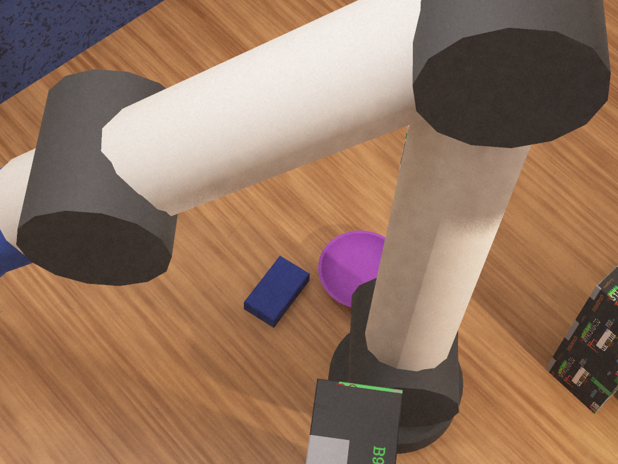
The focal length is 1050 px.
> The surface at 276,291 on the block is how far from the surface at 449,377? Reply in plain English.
They're about 8.4 inches apart.
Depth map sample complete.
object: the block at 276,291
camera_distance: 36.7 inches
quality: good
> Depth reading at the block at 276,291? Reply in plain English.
36.7 inches from the camera.
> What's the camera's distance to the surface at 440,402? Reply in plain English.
It's 31.3 inches away.
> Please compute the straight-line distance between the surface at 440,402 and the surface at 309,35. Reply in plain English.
I get 14.8 inches.
